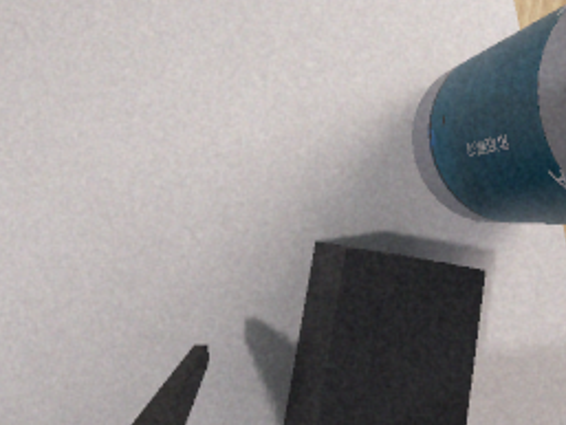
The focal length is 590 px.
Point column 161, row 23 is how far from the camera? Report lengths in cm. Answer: 18.4cm
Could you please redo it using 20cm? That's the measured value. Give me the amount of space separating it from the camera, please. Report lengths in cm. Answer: 20cm
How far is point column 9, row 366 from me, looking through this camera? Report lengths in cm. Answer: 19.4cm
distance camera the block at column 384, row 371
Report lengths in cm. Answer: 16.7cm
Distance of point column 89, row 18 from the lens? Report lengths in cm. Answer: 19.7cm
